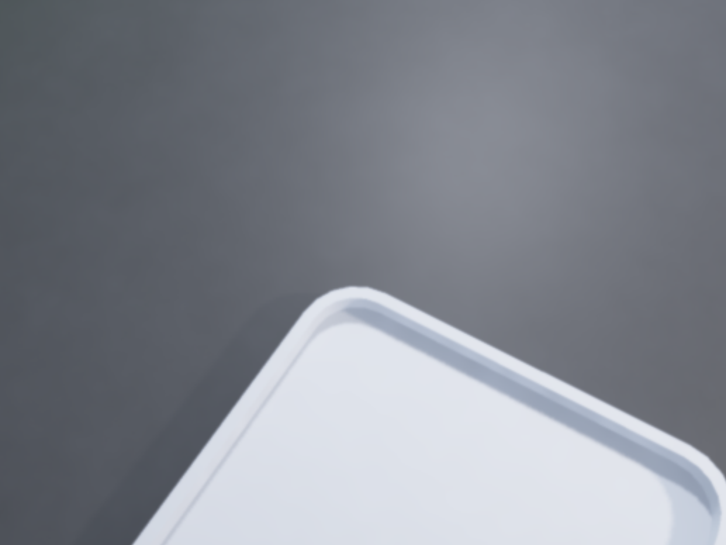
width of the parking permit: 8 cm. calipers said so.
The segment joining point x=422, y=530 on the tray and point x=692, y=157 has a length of 32.1 cm.
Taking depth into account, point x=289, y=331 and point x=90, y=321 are 11.9 cm apart.
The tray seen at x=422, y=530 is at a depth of 32.9 cm.
